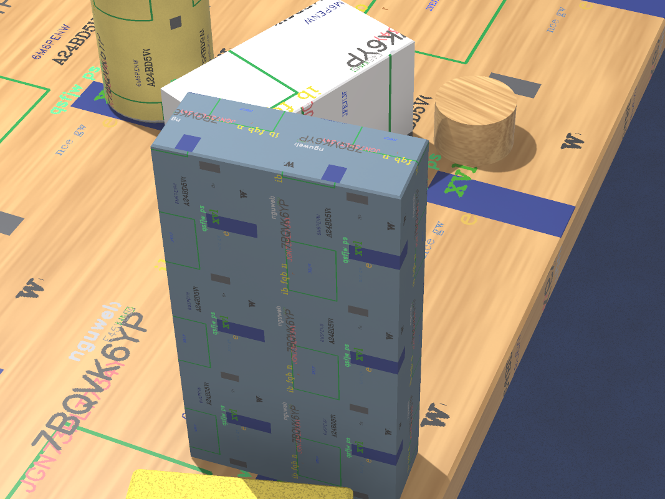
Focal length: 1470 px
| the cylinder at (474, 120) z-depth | 80.3 centimeters |
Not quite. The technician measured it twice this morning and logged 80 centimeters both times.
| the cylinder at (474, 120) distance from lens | 80 centimeters |
